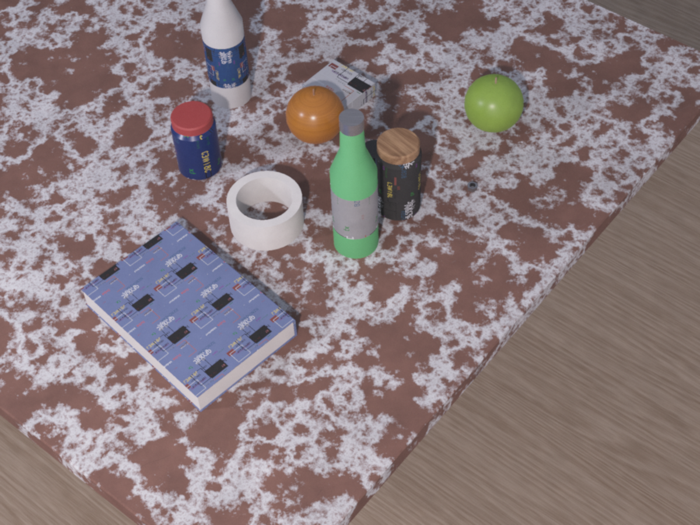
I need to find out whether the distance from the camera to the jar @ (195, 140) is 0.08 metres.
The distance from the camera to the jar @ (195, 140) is 1.62 metres.
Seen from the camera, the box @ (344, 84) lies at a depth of 1.77 metres.
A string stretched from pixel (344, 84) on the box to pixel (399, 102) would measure 0.09 metres.
